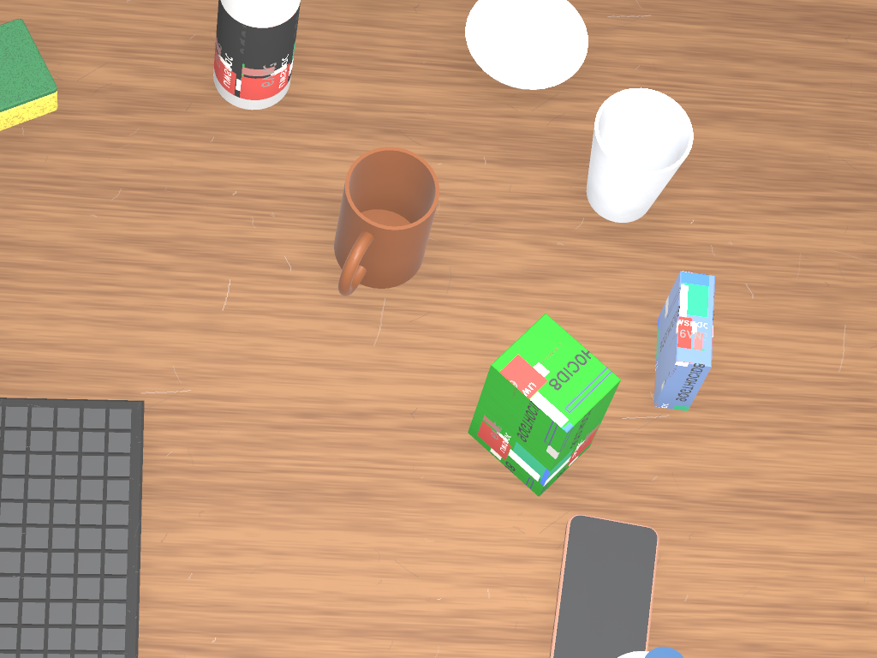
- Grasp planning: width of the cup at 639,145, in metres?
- 0.07 meters
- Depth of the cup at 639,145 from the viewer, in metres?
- 1.87 meters
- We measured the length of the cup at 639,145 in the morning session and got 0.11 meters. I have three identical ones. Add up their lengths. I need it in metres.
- 0.33 meters
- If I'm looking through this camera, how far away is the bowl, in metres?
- 1.94 meters
